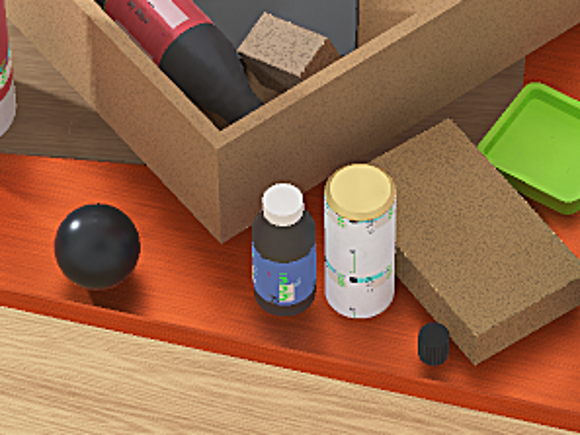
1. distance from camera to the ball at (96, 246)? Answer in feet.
Roughly 8.6 feet from the viewpoint.
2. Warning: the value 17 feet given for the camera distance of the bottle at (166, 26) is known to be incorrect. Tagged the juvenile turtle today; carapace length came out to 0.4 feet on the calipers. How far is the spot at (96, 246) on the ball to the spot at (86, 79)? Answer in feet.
Roughly 0.6 feet.
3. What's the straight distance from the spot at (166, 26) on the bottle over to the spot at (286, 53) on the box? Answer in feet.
approx 0.3 feet
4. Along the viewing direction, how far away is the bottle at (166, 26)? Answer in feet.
The bottle at (166, 26) sits about 9 feet away.
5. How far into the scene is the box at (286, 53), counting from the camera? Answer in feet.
The camera is 8.9 feet from the box at (286, 53).
